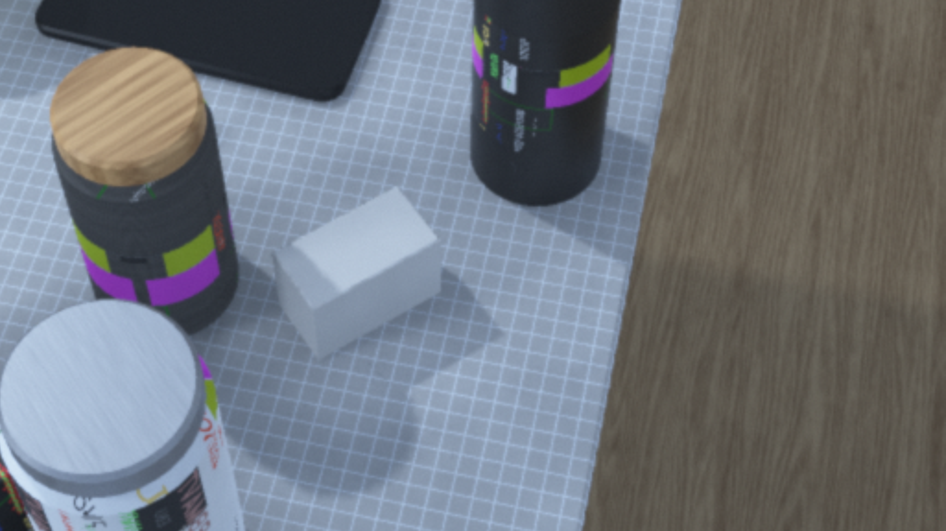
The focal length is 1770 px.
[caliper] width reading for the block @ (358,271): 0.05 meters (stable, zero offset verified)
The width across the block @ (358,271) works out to 0.05 meters.
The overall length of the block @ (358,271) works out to 0.07 meters.
